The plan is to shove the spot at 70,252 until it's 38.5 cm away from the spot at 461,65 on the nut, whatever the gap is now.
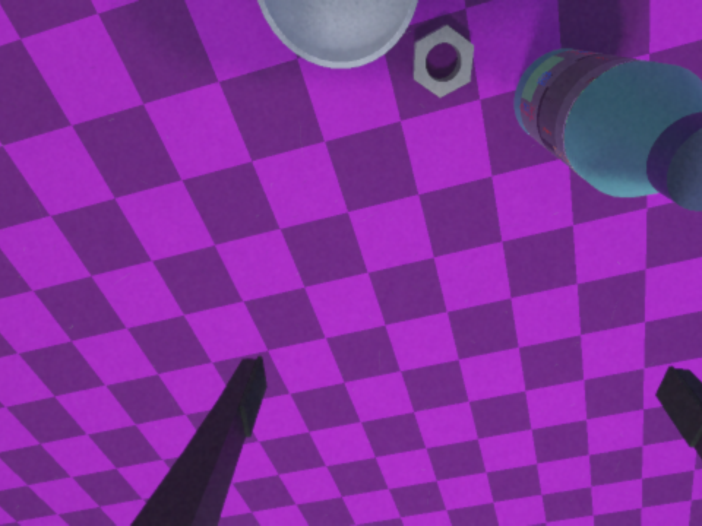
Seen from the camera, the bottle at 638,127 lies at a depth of 15.1 cm.
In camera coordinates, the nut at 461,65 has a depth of 24.4 cm.
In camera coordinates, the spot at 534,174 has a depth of 28.7 cm.
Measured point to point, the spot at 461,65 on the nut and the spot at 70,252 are 30.1 cm apart.
